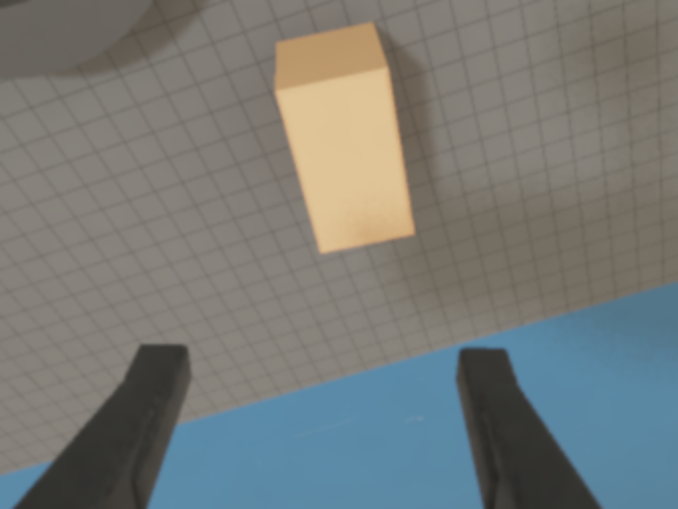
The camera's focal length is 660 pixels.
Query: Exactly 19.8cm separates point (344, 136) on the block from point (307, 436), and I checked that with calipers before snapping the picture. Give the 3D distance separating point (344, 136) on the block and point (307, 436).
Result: Using the given value, 19.8cm.
